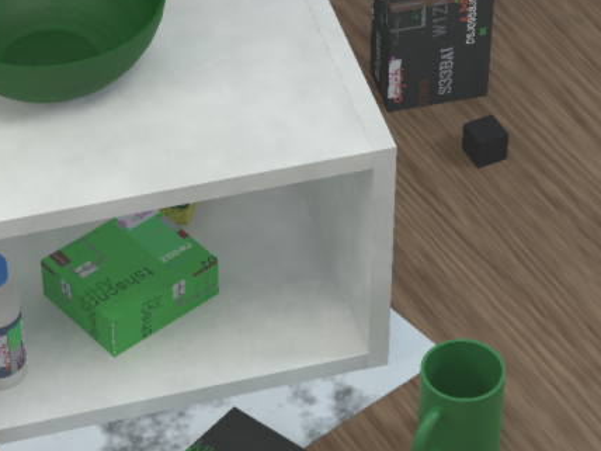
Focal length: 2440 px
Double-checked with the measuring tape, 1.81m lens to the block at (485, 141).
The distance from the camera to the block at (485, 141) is 1.81m.
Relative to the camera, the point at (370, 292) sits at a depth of 1.63m.
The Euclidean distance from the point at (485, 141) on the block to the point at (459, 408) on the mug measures 0.31m.
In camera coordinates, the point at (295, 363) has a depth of 1.66m.
